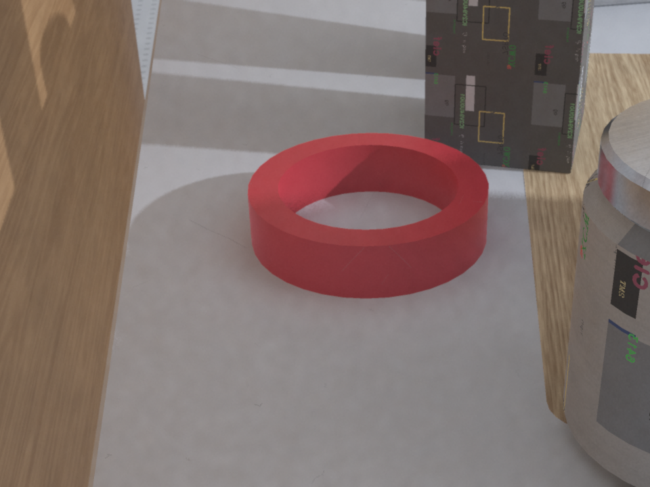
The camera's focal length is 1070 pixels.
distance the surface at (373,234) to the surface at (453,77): 12 cm.
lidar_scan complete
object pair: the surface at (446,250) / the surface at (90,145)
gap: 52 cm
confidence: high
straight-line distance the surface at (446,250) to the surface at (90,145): 52 cm.
